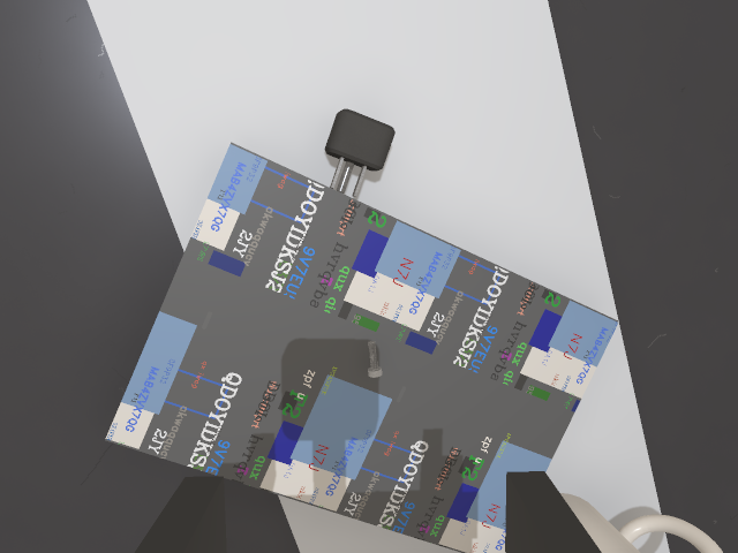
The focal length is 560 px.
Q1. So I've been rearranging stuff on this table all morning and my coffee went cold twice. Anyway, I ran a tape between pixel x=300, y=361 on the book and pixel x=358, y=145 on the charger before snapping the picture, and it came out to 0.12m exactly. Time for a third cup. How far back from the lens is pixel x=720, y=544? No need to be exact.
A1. In camera coordinates, pixel x=720, y=544 has a depth of 0.42m.

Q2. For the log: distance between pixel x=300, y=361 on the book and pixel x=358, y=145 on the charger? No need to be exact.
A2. Straight-line distance, pixel x=300, y=361 on the book to pixel x=358, y=145 on the charger: 0.12m.

